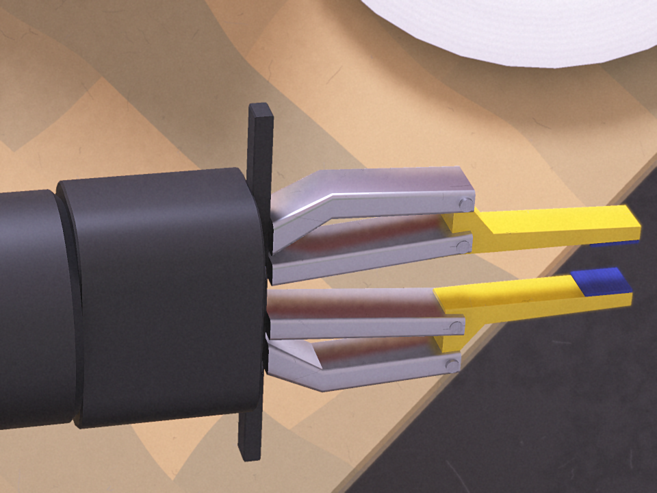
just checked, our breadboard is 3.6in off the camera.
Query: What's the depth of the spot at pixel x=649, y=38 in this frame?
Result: Its depth is about 38.4in.
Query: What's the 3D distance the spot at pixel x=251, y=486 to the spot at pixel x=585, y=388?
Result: That's roughly 26.6in.
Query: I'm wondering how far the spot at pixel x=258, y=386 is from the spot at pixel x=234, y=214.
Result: About 2.3in, straight-line.
